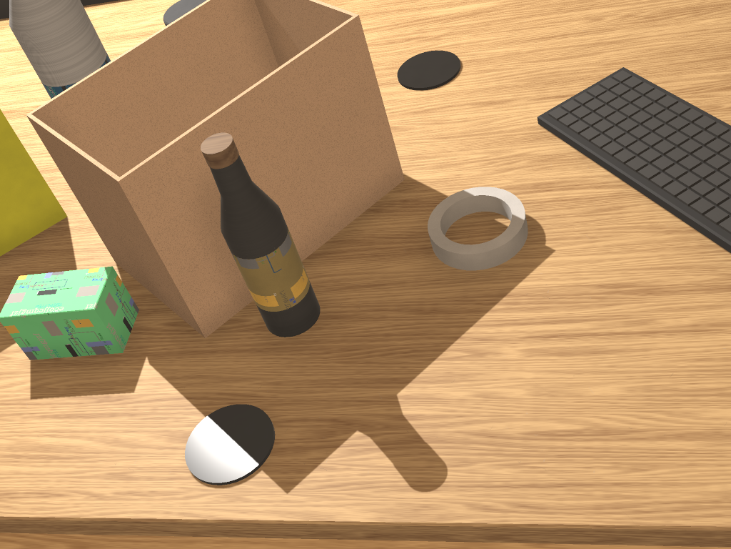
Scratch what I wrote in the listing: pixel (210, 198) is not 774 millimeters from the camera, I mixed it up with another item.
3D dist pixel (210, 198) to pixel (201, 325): 144 millimeters
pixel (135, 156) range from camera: 1069 millimeters
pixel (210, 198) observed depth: 916 millimeters
